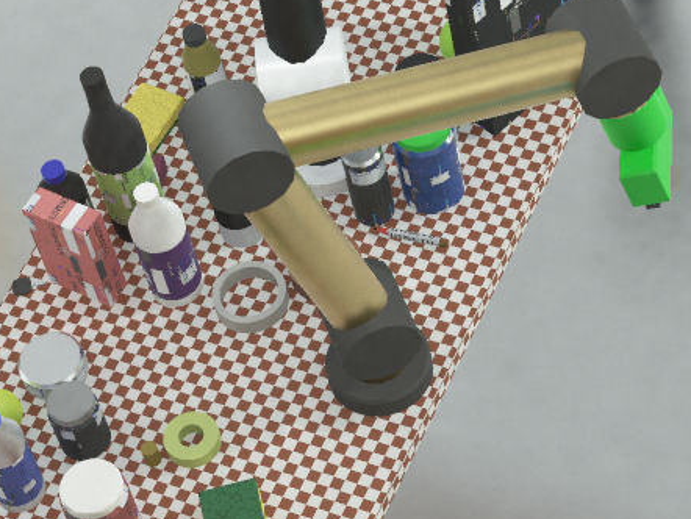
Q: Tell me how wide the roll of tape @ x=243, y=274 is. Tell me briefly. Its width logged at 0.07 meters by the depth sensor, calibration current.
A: According to the information above, 0.07 meters.
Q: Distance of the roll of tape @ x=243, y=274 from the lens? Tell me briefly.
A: The depth is 2.57 meters.
